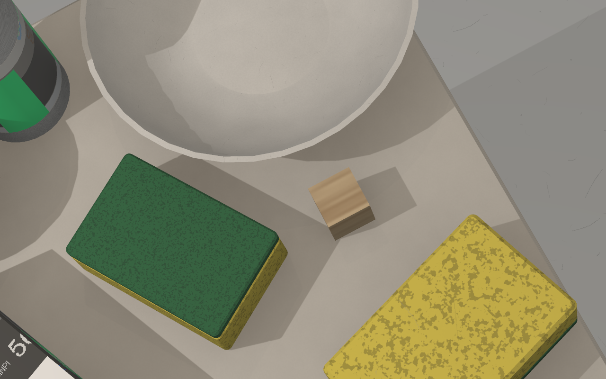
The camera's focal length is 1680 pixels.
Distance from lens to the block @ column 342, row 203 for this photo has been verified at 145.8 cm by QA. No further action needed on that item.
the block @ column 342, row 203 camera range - 145.8 cm
